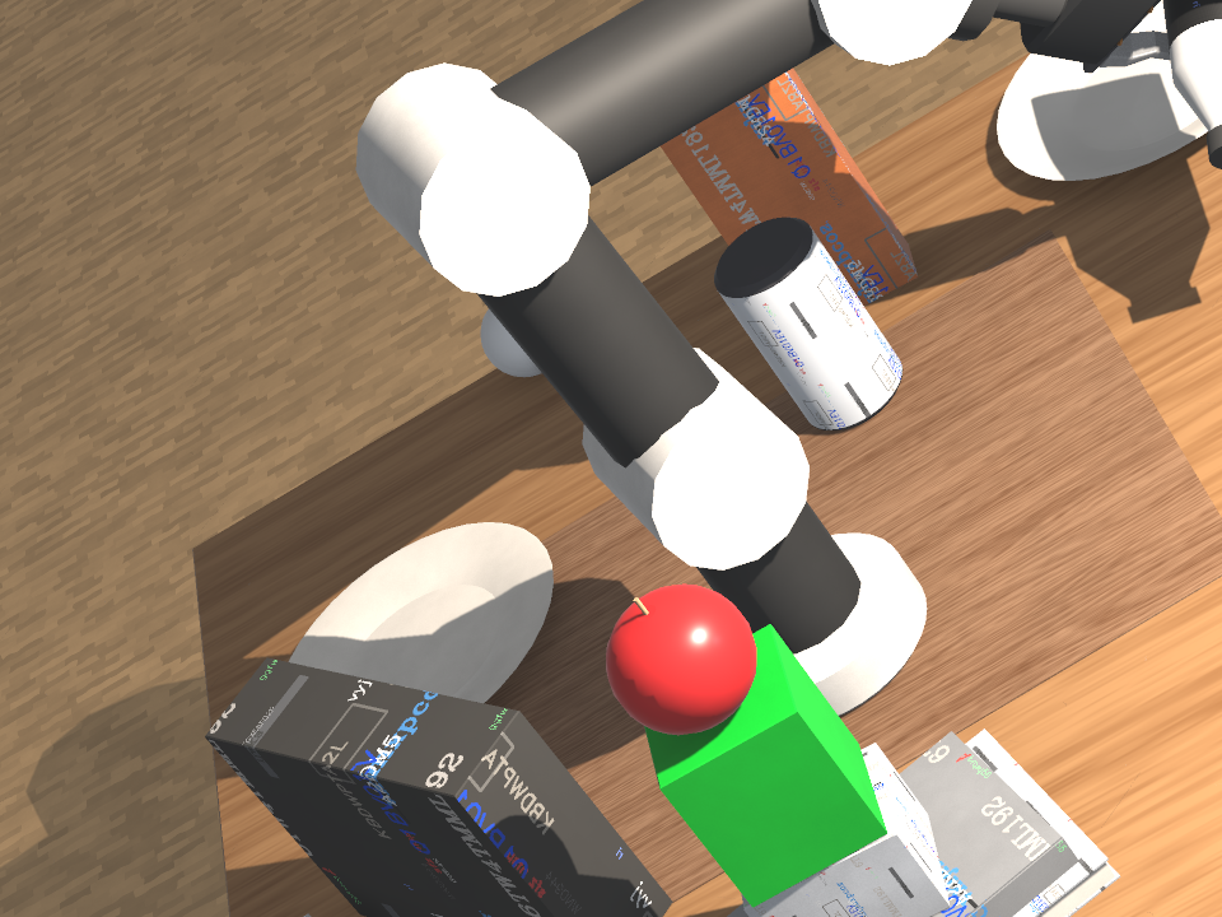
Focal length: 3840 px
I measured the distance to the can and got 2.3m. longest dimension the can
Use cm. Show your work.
Depth ≈ 230.0 cm, as given
Edges: (746, 232), (872, 417)
Size in pixels = √((872 - 746)² + (417 - 232)²) = 224 px
True size = depth · size in pixels / focal length = 230.0 · 224 / 3840 = 13.4 cm
